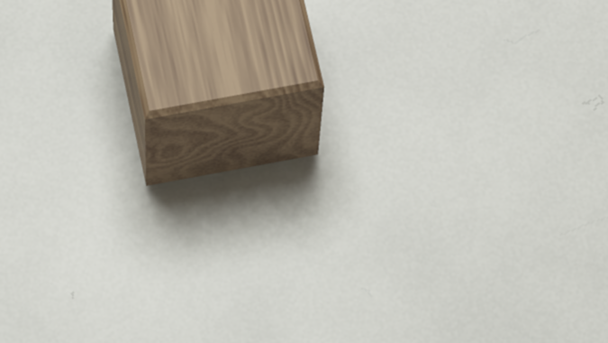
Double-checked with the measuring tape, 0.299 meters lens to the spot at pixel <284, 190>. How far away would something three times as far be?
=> 0.897 meters
